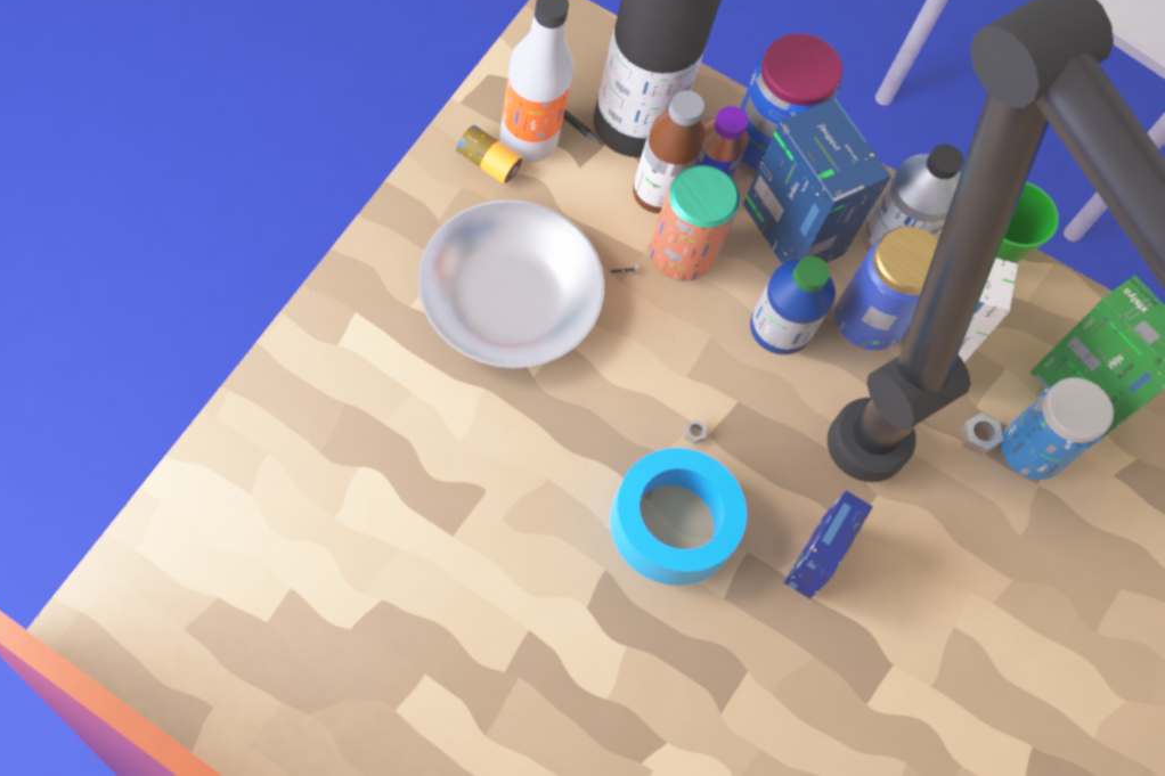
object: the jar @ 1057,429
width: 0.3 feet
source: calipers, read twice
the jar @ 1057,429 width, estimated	0.3 feet.
